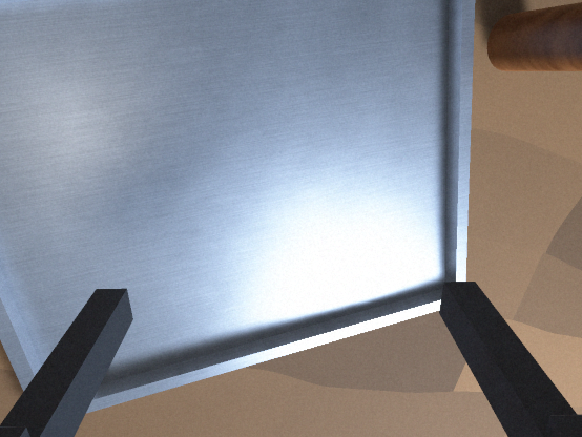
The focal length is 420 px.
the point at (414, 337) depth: 23.8 cm
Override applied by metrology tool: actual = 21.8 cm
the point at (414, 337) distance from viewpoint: 21.8 cm
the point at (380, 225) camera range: 18.7 cm
